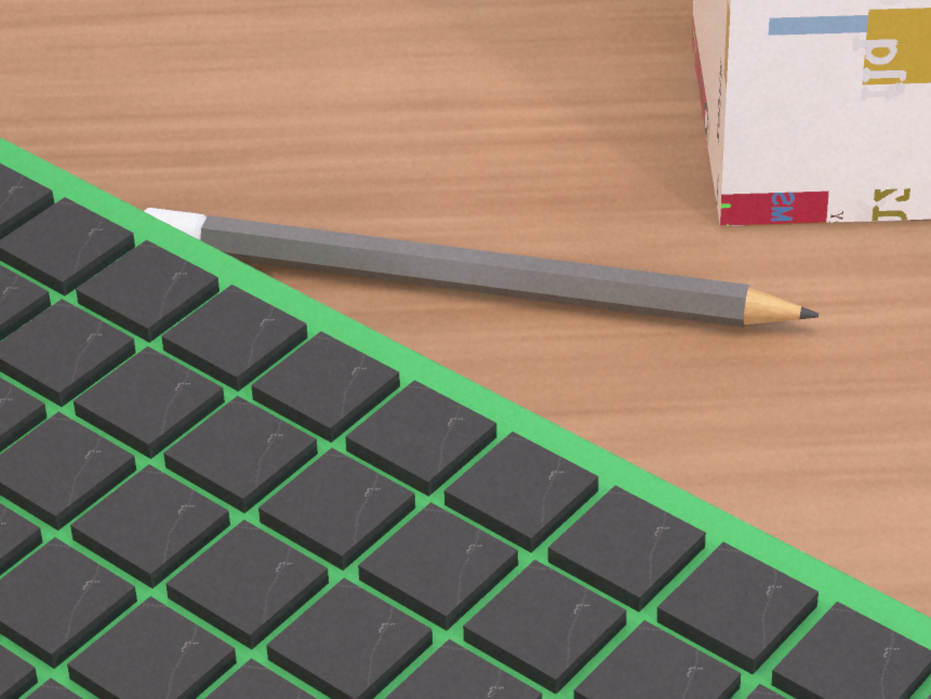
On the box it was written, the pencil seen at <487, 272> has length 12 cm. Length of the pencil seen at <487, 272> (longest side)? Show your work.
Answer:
Physical span ≈ 12.0 cm (from the question)
There's nothing to calculate: the length is 12.0 cm.
